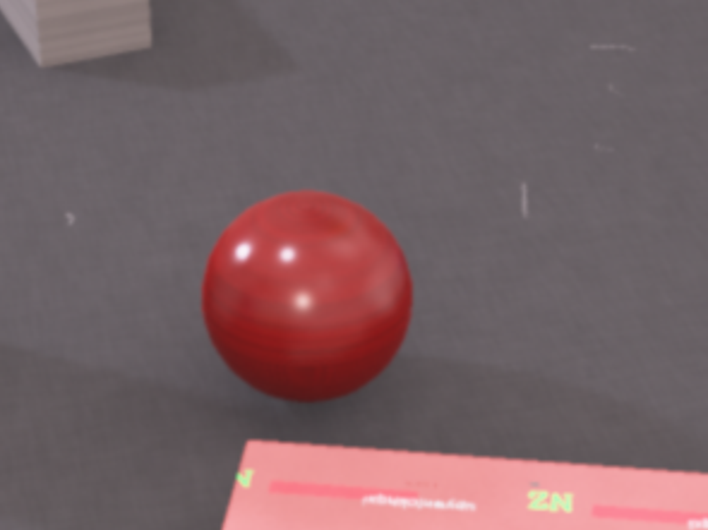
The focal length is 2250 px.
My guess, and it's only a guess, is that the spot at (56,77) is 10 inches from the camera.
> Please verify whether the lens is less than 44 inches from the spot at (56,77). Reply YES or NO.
YES
